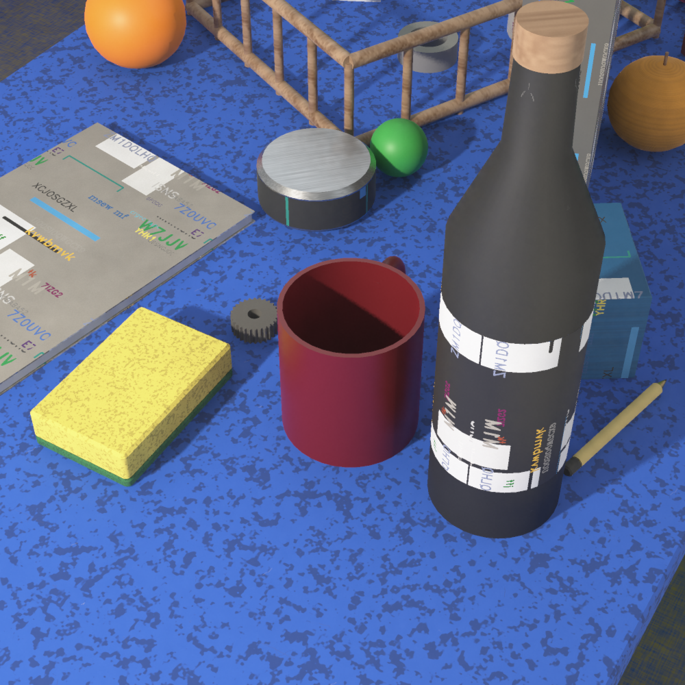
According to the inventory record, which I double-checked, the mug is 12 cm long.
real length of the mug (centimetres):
12
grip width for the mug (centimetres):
7.9
